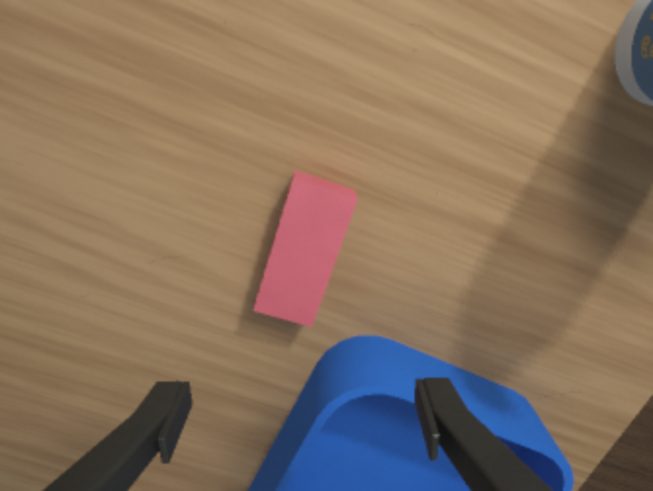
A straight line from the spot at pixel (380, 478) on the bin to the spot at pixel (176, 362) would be 0.174 m long.
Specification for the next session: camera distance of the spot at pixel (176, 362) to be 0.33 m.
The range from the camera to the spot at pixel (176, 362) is 0.329 m.
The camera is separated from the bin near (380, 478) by 0.362 m.
